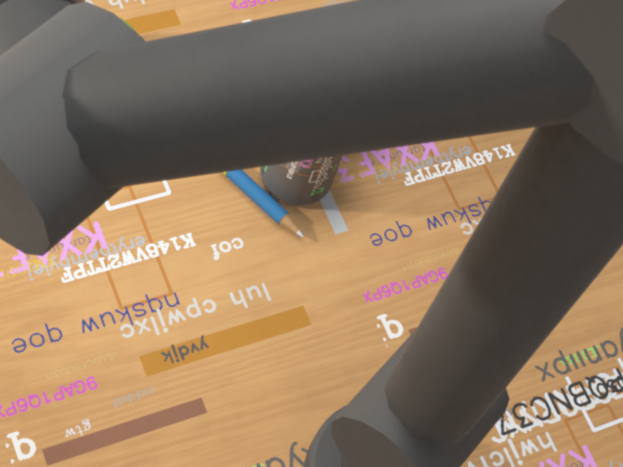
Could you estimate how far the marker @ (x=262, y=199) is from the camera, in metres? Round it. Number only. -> 1.1
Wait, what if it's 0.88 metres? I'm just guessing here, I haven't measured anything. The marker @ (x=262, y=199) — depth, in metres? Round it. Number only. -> 1.1
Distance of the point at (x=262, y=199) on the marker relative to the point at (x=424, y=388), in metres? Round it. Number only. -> 0.36
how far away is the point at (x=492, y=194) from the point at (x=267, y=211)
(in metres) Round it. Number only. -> 0.21
